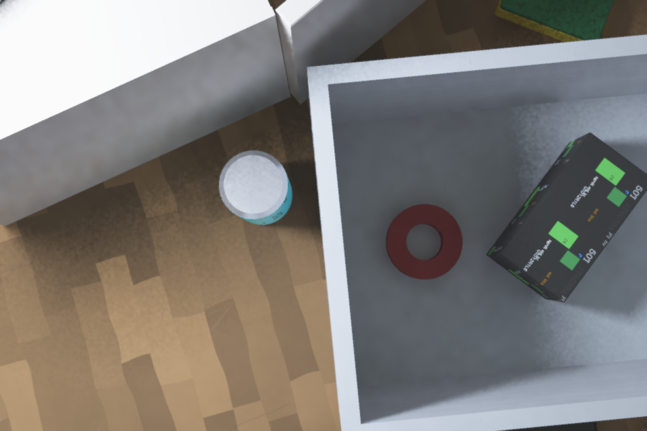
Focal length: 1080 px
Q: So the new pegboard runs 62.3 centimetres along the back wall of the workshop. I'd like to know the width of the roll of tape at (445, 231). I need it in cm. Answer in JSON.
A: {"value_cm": 6.5}
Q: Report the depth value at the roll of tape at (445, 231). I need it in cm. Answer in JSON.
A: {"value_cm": 93.9}
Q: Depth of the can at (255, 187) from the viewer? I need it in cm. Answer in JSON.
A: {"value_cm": 82.8}
